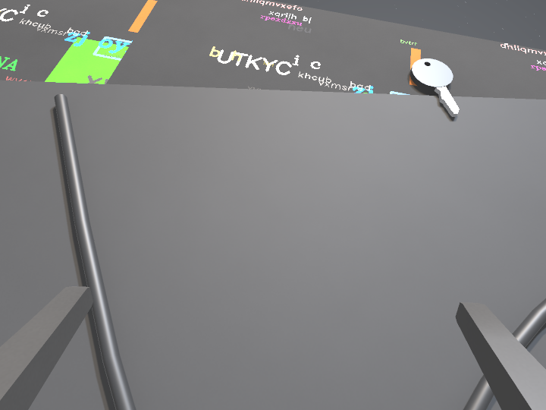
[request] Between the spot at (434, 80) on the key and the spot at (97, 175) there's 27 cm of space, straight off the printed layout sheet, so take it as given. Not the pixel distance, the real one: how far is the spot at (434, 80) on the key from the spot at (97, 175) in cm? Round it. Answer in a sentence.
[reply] The answer is 27 cm.
